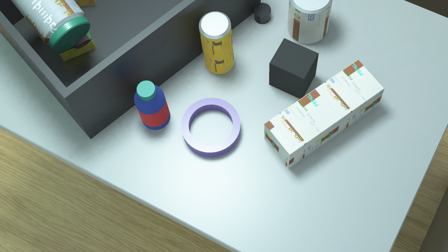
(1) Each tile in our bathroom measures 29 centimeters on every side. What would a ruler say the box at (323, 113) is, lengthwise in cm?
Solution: 20.7
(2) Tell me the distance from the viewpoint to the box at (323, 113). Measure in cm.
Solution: 111.3
